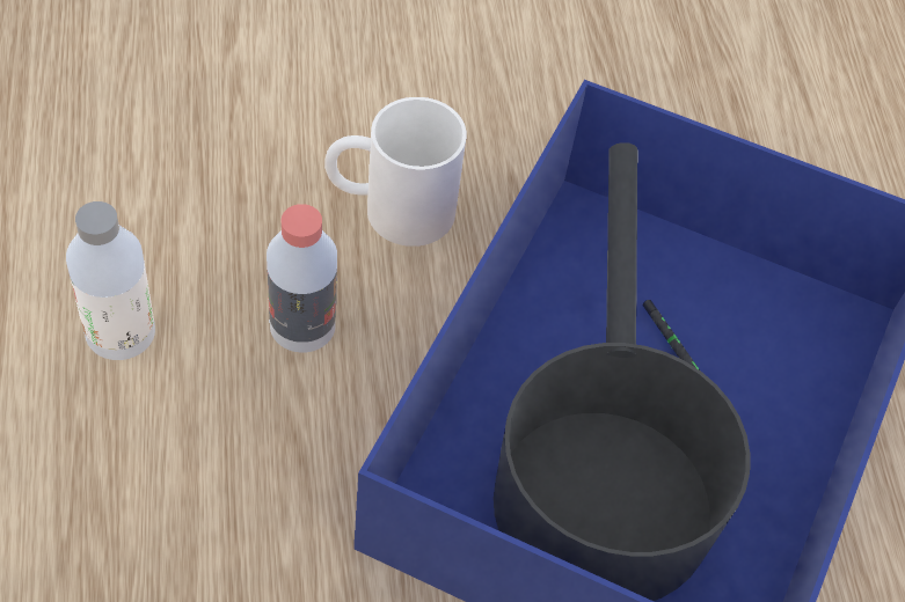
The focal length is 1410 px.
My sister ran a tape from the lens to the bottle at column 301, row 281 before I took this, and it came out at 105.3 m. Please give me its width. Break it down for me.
105.3 m can't be right, so I'll go by the picture.
Depth ≈ 105.3 cm
Opposite edges: (268, 278), (336, 278)
Size in the image = 336 − 268 = 68 px
Actual size = depth × size in the image ÷ focal length = 105.3 × 68 ÷ 1410 = 5.1 cm
